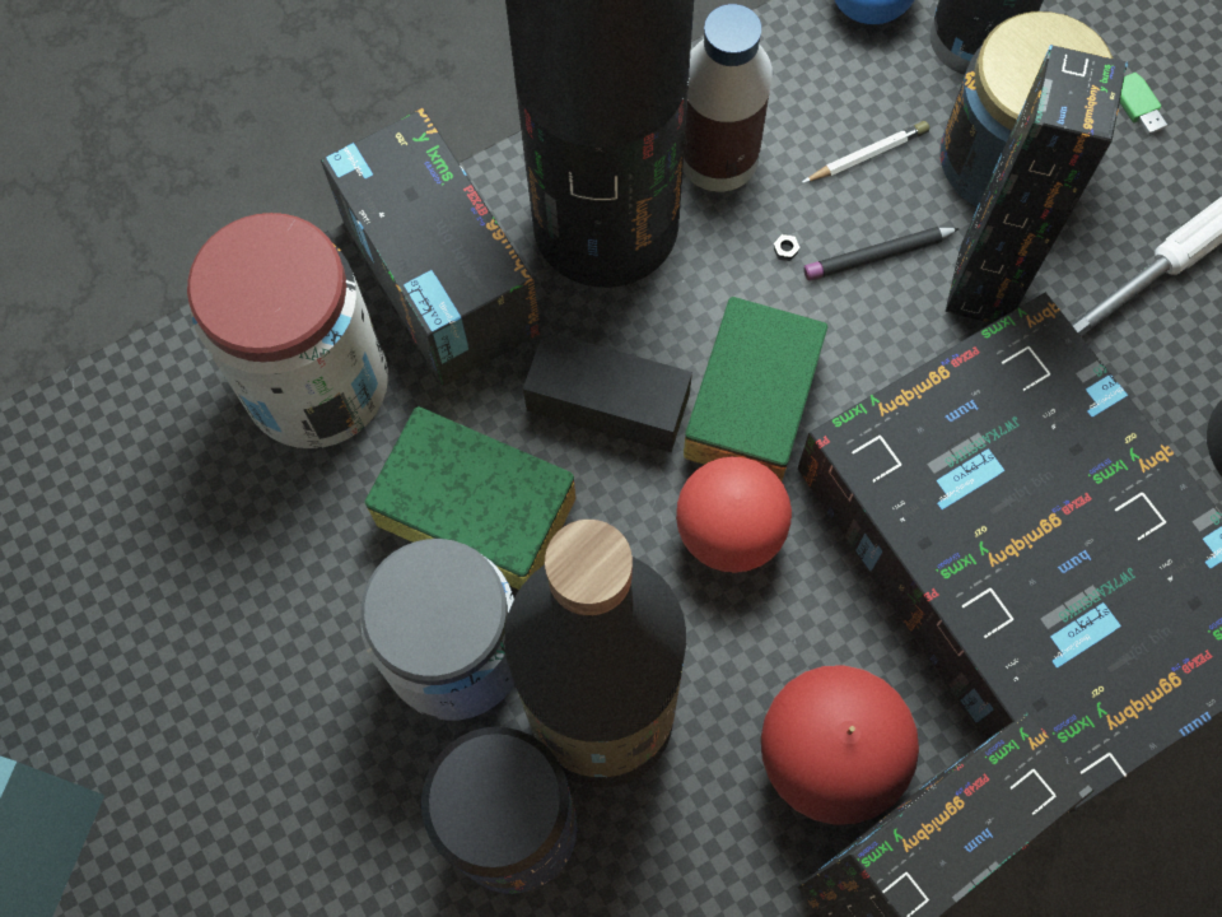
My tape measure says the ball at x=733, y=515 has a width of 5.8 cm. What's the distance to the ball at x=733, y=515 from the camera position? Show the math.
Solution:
Real size = 5.8 cm (your figure)
Opposite edges: (676, 514), (791, 514)
Size in pixels = 791 - 676 = 115 px
Focal length ≈ 1490 px
Distance = focal length * real size / size in pixels = 1490 * 5.8 / 115 = 75.1 cm
